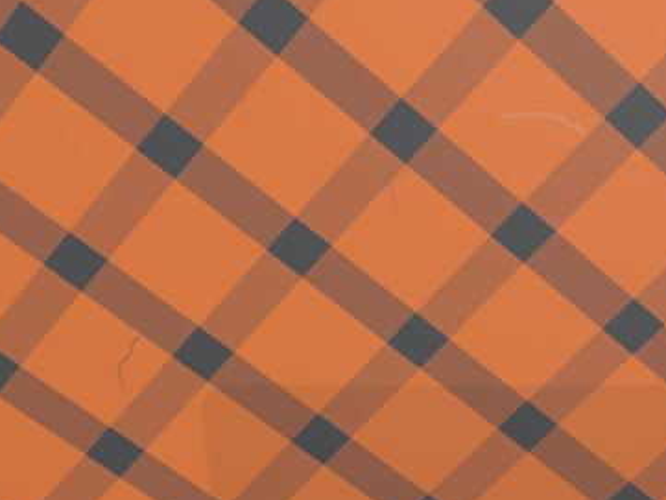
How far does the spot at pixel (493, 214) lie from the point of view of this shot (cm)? 14.7
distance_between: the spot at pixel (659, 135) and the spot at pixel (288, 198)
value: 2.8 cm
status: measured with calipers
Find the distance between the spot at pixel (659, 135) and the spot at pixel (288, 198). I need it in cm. 2.8
